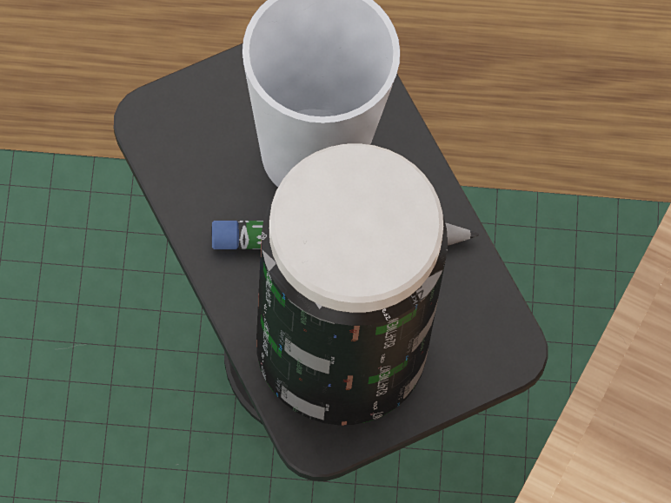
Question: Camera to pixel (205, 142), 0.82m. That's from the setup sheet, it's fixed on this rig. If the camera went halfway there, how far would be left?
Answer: 0.41m

